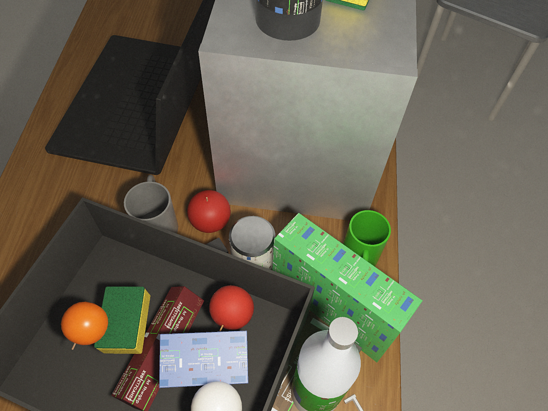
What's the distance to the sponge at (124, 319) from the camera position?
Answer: approximately 740 millimetres
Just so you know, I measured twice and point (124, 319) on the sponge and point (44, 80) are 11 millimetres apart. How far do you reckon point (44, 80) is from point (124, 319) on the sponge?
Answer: 11 millimetres can't be right. It looks like about 1910 millimetres.
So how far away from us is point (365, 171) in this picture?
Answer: approximately 805 millimetres
